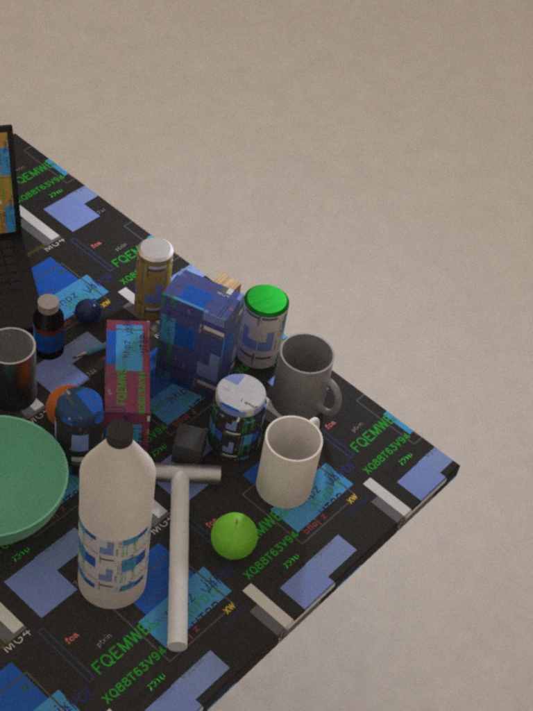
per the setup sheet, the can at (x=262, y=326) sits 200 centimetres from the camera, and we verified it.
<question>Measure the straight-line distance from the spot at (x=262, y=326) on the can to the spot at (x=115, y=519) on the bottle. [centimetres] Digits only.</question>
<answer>52</answer>
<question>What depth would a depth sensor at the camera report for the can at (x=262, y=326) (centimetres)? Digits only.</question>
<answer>200</answer>
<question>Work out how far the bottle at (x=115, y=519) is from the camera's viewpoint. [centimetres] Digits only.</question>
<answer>159</answer>
